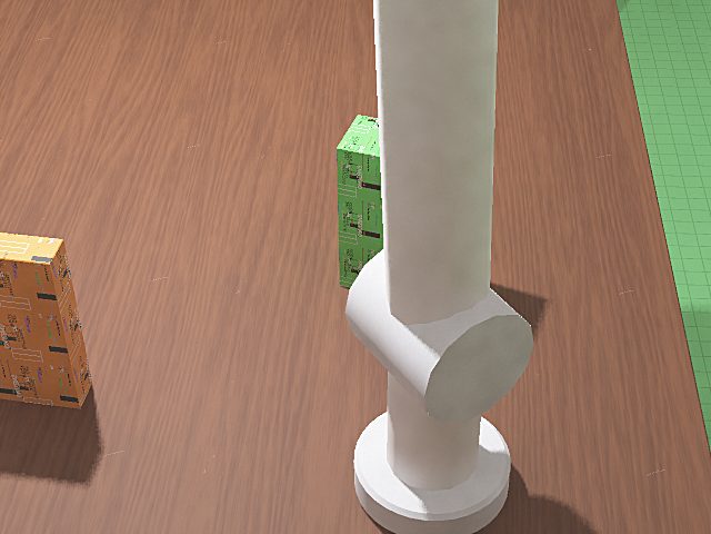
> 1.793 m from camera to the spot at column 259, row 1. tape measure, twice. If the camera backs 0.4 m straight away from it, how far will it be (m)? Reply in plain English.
Going by the figure you gave, it's 2.193 m.
